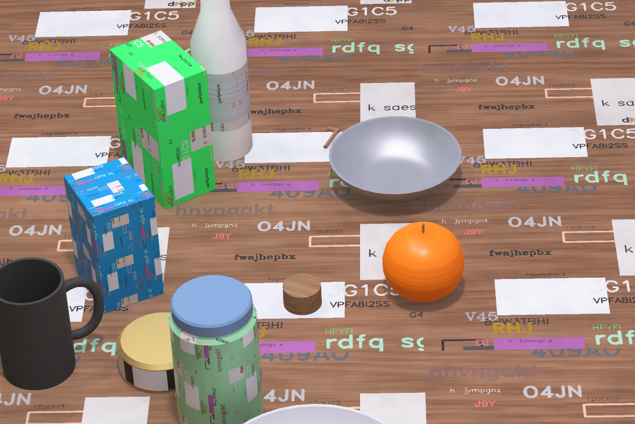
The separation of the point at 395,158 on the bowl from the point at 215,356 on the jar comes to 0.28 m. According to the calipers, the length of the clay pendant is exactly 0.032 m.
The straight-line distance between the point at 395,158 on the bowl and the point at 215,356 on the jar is 0.28 m.
